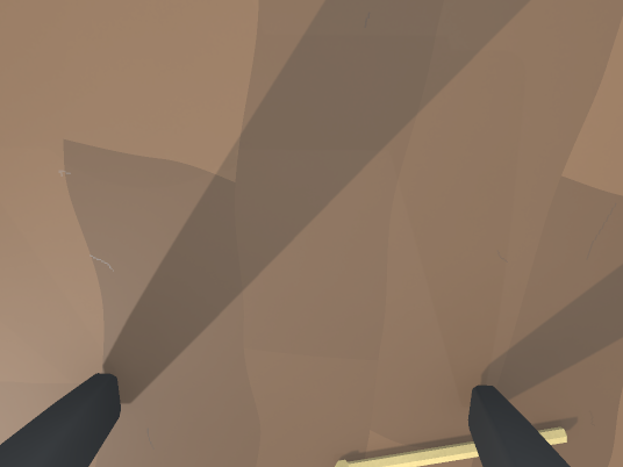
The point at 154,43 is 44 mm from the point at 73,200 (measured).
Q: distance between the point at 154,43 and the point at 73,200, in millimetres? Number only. 44
